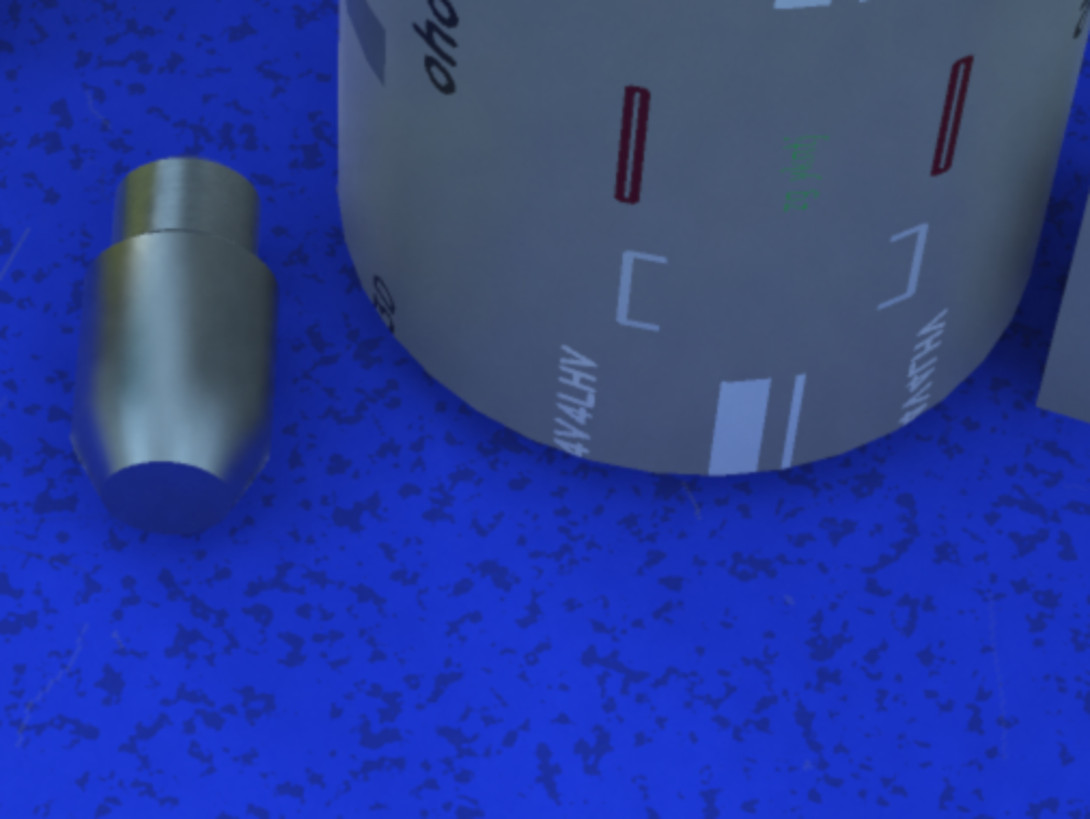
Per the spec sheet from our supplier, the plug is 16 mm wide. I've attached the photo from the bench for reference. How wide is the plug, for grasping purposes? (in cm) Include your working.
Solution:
Physical size = 1.6 cm (from the question)
There's nothing to calculate: the width is 1.6 cm.
